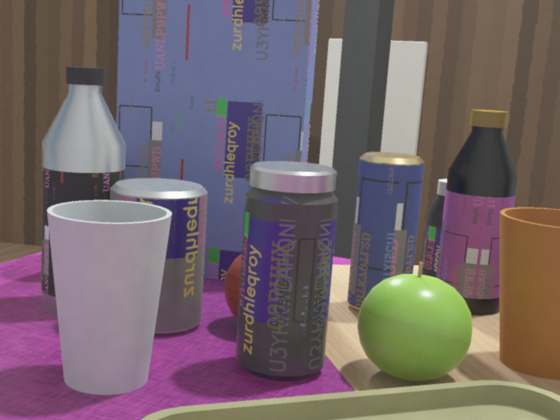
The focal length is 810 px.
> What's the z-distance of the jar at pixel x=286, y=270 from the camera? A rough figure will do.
About 51 cm.
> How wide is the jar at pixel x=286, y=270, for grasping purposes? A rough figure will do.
About 6 cm.
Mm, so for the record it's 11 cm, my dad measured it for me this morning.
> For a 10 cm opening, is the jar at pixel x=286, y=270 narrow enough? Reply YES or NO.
NO.
